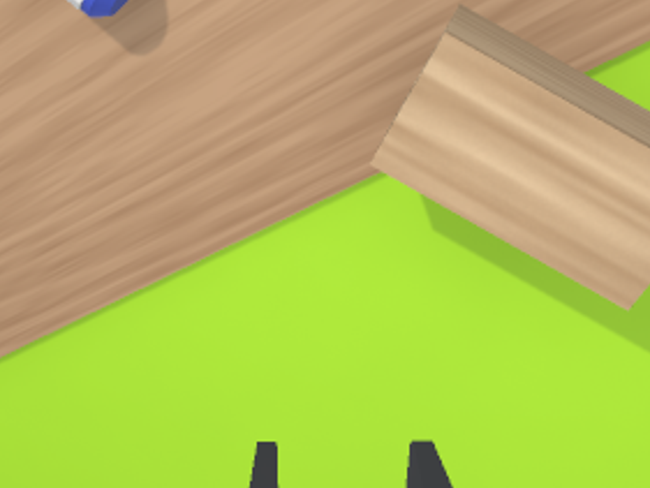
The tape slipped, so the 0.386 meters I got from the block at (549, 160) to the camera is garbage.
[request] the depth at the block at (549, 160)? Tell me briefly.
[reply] The camera depth at the block at (549, 160) is 0.181 meters.
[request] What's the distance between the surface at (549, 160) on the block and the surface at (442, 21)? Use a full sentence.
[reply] The surface at (549, 160) on the block and the surface at (442, 21) are 0.041 meters apart.
